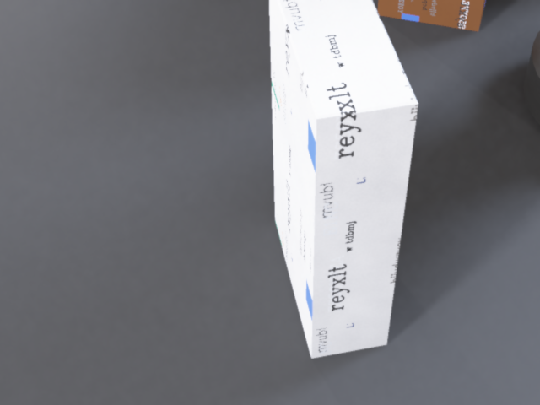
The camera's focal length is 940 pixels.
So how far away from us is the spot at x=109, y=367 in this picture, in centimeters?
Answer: 45 cm
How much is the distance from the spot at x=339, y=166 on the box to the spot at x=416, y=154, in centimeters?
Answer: 20 cm
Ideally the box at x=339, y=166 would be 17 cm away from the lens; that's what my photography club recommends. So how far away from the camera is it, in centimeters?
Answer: 35 cm
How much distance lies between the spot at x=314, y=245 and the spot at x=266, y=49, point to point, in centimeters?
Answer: 25 cm
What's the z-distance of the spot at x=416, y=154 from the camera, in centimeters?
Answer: 54 cm
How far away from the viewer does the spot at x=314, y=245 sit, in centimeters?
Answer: 39 cm
